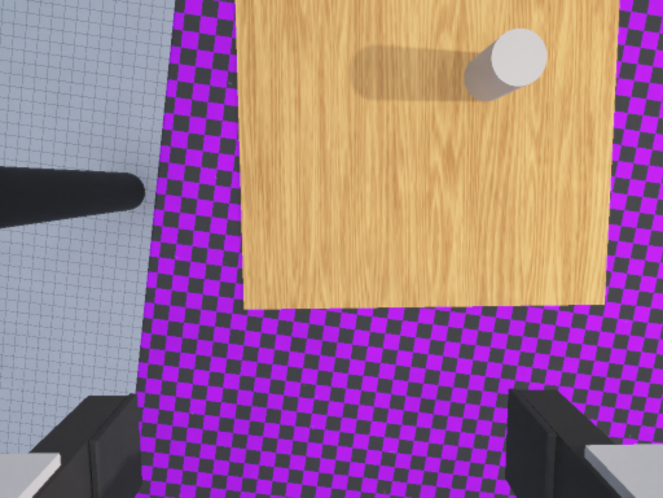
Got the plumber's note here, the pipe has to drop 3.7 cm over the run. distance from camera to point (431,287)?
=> The depth is 44.9 cm.
